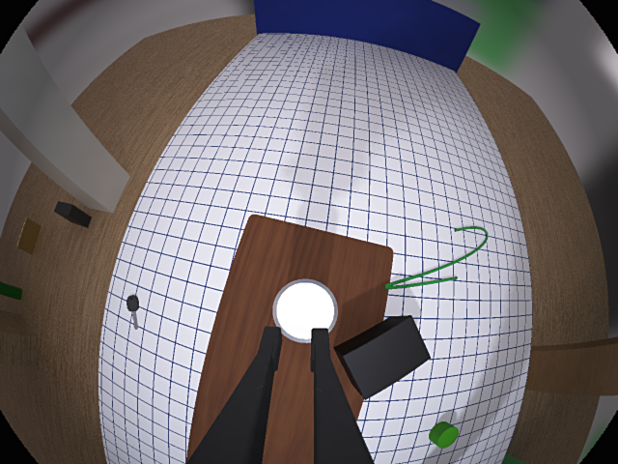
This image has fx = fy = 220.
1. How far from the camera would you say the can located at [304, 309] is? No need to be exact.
about 0.17 meters
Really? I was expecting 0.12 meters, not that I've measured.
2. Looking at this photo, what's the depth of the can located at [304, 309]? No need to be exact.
about 0.17 meters
